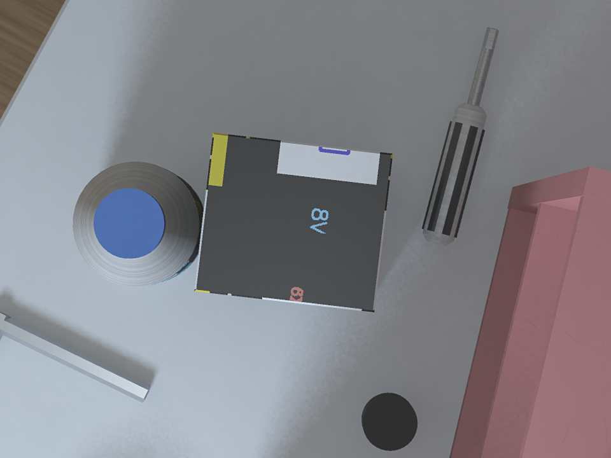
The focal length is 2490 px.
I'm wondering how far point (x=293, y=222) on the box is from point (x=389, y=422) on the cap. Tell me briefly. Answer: 5.5 inches or so.
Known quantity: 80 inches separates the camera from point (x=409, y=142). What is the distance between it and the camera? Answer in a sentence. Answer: The camera is 80 inches from point (x=409, y=142).
